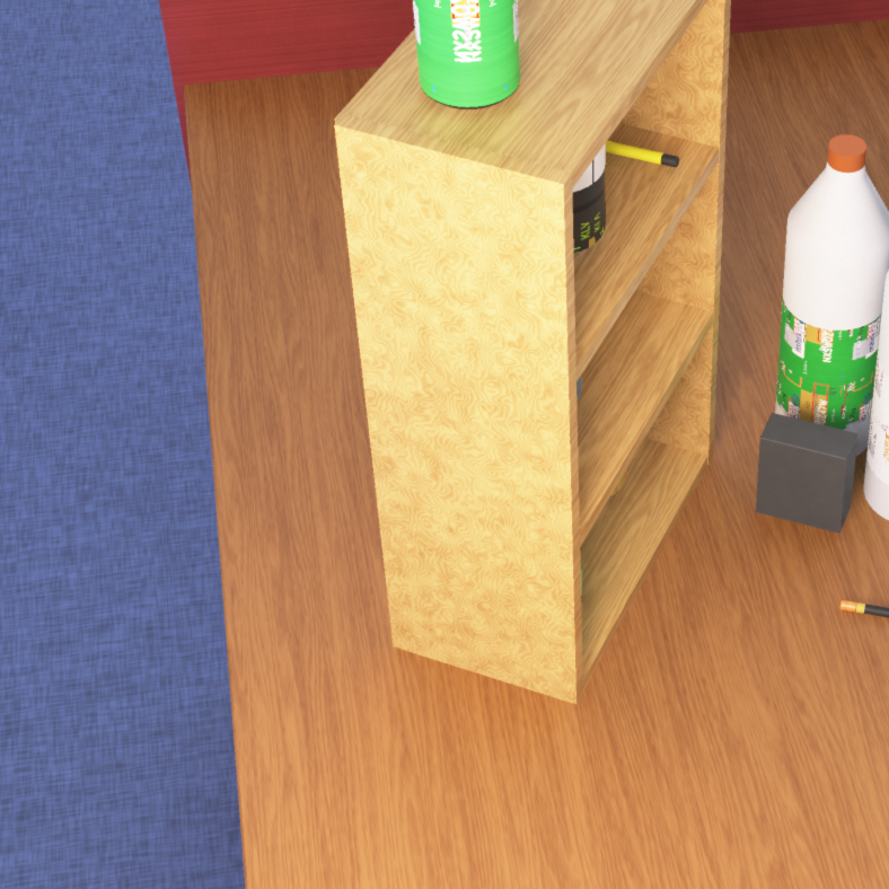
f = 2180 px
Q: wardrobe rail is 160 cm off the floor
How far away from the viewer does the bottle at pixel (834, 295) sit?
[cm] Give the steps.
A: Physical size: about 8.2 cm
Edge pixels: (784, 287), (882, 298)
Apparent size = sqrt((882 - 784)^2 + (298 - 287)^2) = 99 px
Depth = focal length * physical size / apparent size = 2180 * 8.2 / 99 = 180.6 cm
